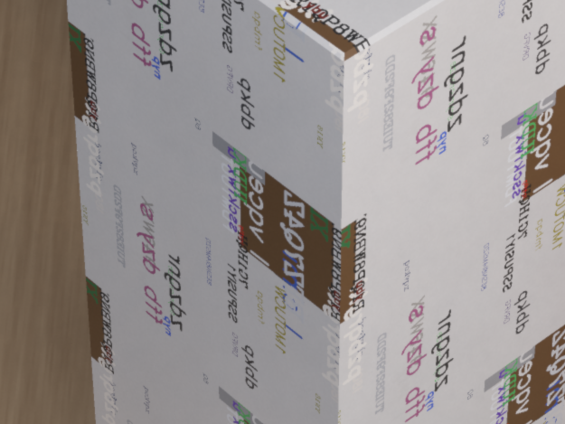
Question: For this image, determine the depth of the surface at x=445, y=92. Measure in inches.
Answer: 19.9 inches.

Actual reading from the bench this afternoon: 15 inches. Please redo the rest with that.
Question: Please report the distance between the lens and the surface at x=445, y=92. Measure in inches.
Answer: 15 inches.

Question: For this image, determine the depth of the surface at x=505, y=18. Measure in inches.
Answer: 15 inches.

